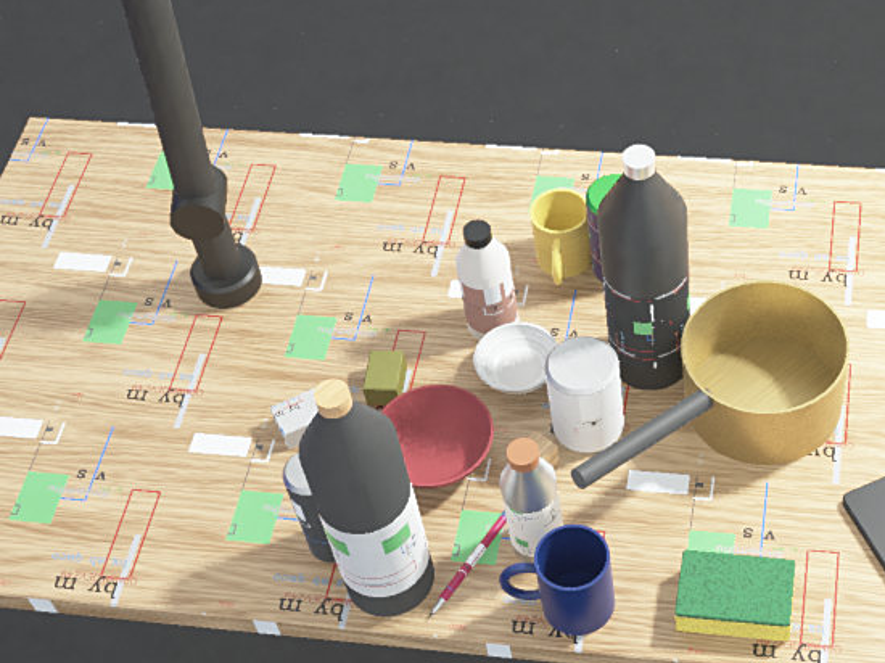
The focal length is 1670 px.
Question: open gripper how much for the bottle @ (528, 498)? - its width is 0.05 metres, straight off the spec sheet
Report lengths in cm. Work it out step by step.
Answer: Actual size = 5.0 cm (your figure)
Answer: 5.0 cm
